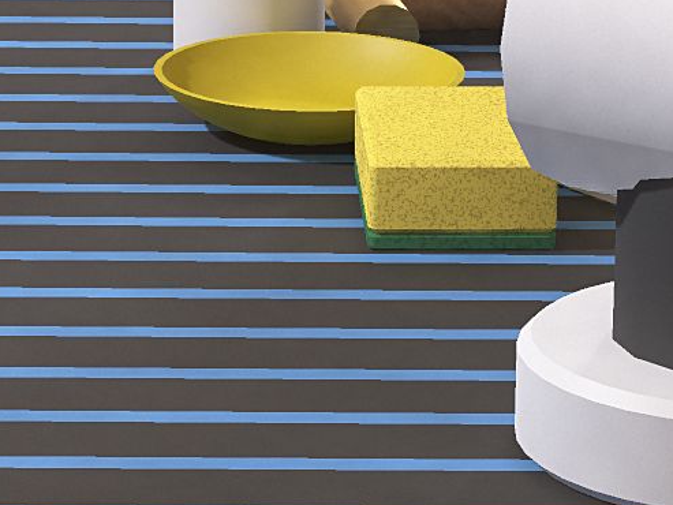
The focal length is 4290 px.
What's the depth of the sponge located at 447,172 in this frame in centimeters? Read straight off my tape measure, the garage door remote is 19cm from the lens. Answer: around 146cm
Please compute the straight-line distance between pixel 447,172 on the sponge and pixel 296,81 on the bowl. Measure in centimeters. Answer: around 21cm
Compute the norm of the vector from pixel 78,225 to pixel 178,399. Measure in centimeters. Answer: around 19cm
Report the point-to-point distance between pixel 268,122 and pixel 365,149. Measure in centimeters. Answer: around 9cm
